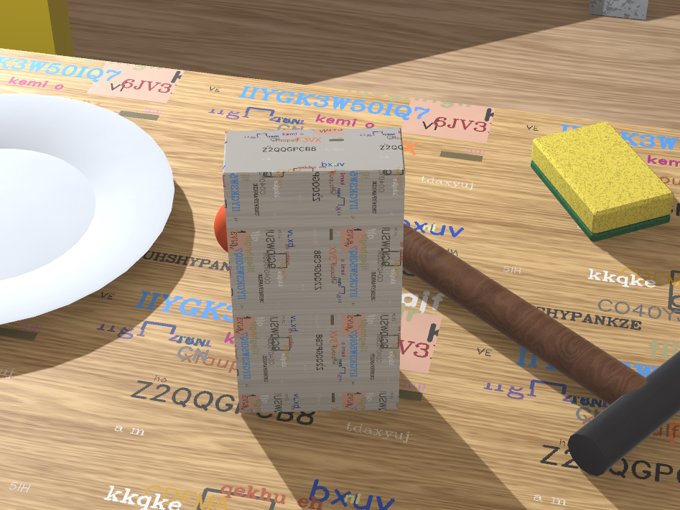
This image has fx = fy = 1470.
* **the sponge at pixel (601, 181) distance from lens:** 39 inches
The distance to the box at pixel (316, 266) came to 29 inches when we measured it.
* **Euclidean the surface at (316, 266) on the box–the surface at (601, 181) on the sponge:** 10 inches
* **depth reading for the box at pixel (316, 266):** 29 inches
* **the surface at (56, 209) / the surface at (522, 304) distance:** 12 inches
